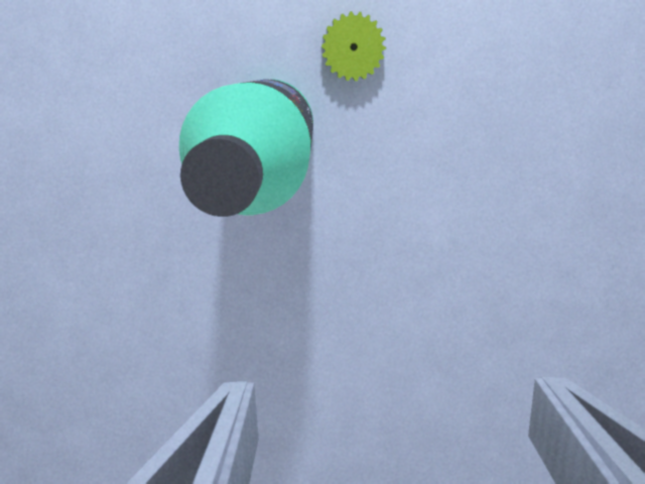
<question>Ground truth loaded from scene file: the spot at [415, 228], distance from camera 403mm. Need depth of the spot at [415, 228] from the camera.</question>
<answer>403mm</answer>
